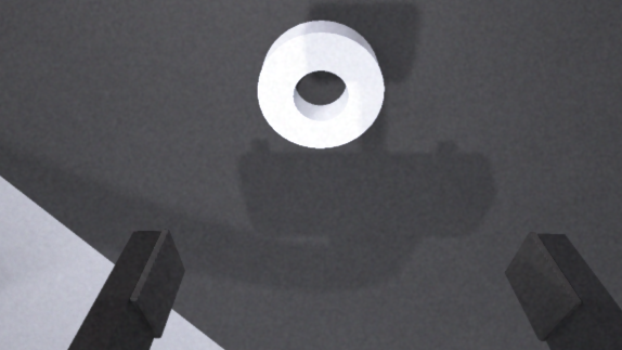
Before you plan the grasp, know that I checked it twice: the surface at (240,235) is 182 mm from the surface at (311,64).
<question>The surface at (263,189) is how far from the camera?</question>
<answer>267 mm from the camera.</answer>
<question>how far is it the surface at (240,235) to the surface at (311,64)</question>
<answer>The stated value is 182 mm.</answer>
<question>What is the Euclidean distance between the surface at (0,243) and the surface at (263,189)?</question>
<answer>I get 2026 mm.</answer>
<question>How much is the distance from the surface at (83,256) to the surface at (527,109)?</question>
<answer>Straight line: 2007 mm.</answer>
